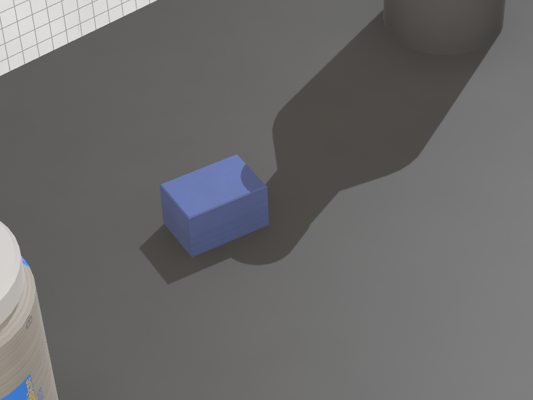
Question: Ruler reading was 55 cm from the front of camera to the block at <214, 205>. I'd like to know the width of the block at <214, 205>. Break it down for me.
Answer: Depth = 55.0 cm (your figure)
Edges: (200, 168), (230, 240)
Size in the image = √((230 − 200)² + (240 − 168)²) = 78 px
Focal length ≈ 1430 px
Physical size = depth × size in the image ÷ focal length = 55.0 × 78 ÷ 1430 = 3.0 cm
